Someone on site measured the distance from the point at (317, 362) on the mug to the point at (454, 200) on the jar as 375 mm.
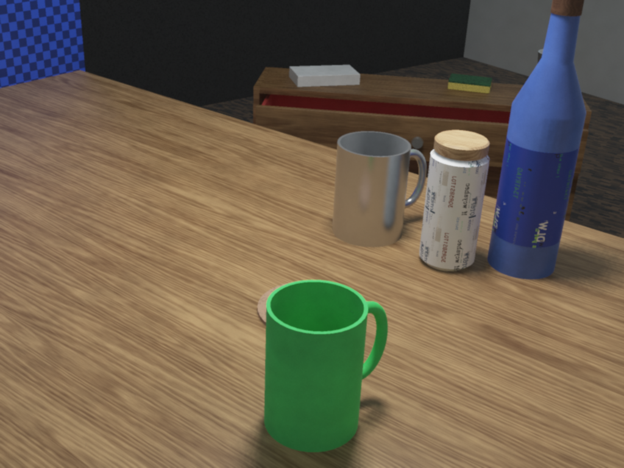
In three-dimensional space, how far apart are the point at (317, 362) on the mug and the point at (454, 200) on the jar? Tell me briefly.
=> 375 mm, going by the figure you gave.
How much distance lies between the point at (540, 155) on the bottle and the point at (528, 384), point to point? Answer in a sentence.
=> It comes to 279 mm.
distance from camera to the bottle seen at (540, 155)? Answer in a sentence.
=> The depth is 942 mm.
